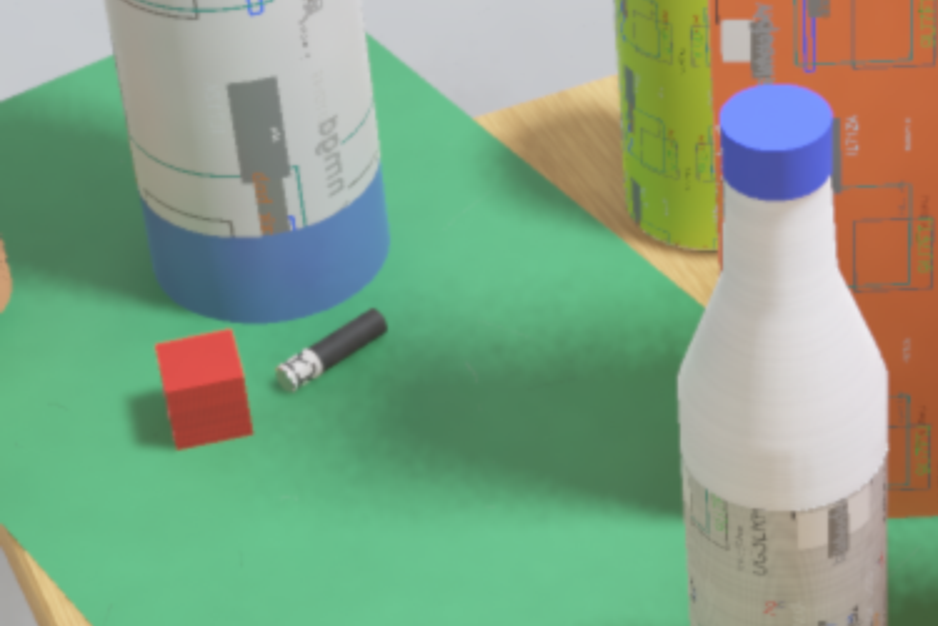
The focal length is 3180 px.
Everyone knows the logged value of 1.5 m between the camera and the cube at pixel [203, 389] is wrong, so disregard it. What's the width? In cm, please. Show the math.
Distance ≈ 108.5 cm
Edge pixels: (167, 397), (243, 381)
Size in pixels = √((243 - 167)² + (397 - 381)²) = 78 px
Physical size = distance · size in pixels / focal length = 108.5 · 78 / 3180 = 2.7 cm
